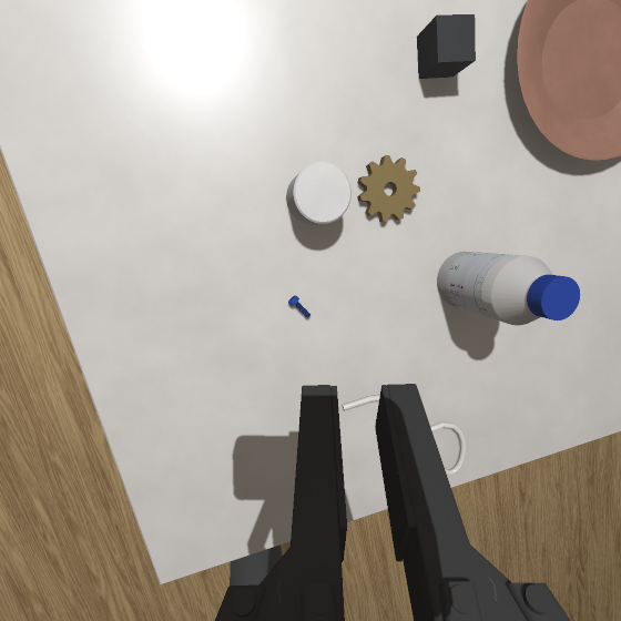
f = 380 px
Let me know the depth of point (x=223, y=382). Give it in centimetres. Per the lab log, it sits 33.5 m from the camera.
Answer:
I think there's been a mix-up: it looks like 33.5 cm, not 33.5 m.
